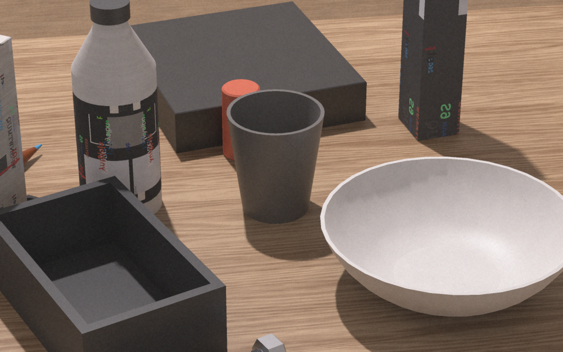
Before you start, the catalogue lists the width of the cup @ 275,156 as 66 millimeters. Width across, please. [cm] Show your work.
True size ≈ 6.6 cm (from the question)
Answer: 6.6 cm
